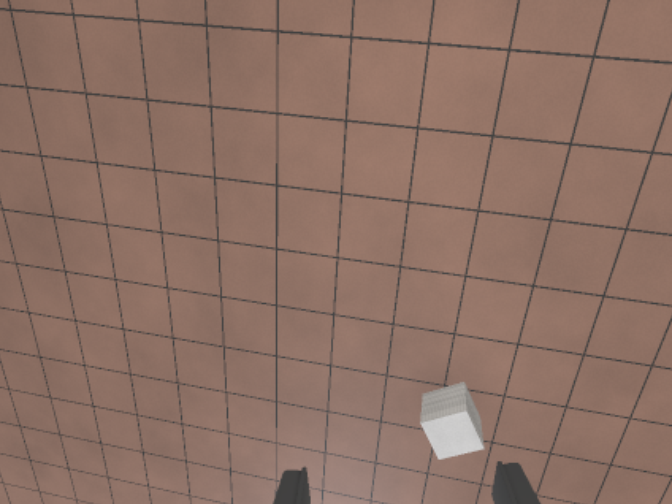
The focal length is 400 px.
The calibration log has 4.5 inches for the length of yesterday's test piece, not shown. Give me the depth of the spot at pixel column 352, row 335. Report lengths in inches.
~7.9 inches
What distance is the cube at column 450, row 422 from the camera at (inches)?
~6.8 inches
